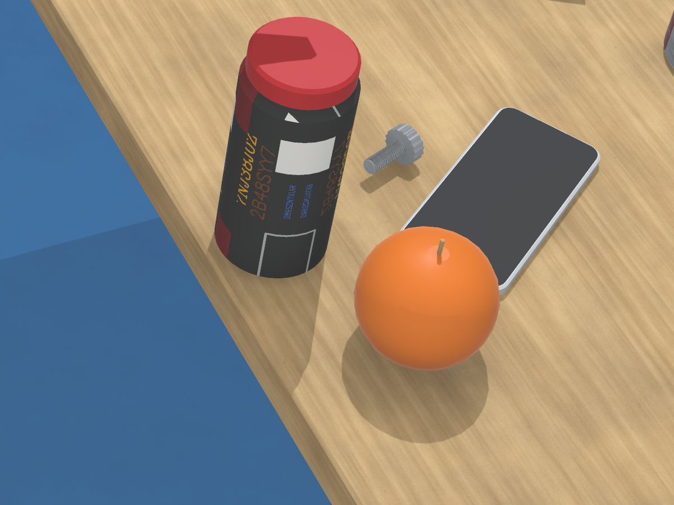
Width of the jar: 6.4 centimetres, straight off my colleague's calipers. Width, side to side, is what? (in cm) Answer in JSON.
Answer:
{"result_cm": 6.4}
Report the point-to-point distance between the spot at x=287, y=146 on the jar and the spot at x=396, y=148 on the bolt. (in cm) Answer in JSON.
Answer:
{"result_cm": 15.9}
